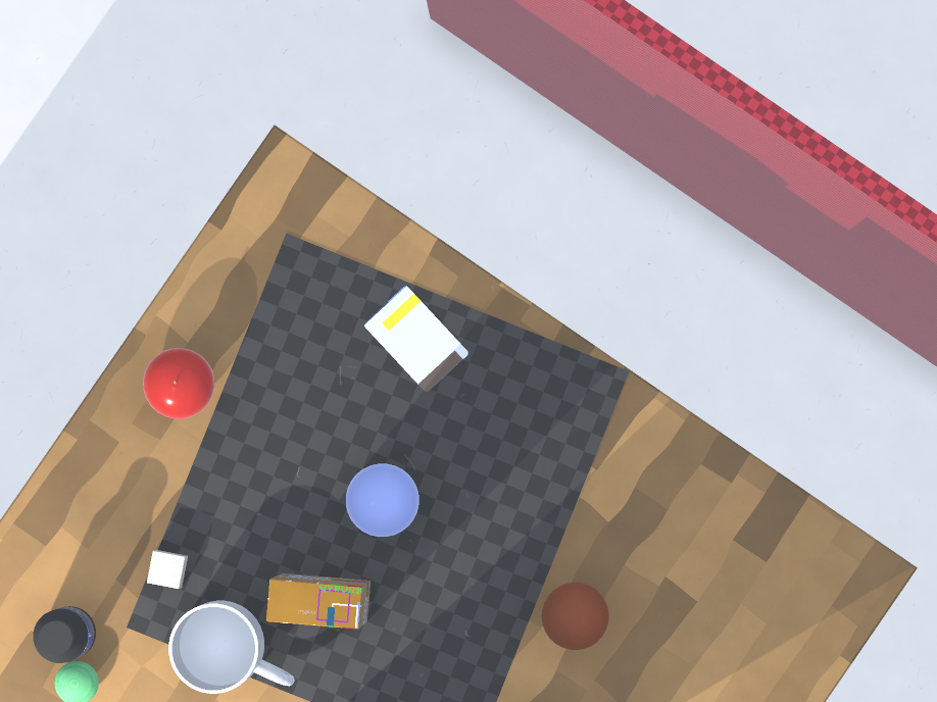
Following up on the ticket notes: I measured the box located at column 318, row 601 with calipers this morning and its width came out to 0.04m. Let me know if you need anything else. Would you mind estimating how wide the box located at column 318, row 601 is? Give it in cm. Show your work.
Physical span = 4.0 cm (given)
There's nothing to calculate: the width is 4.0 cm.
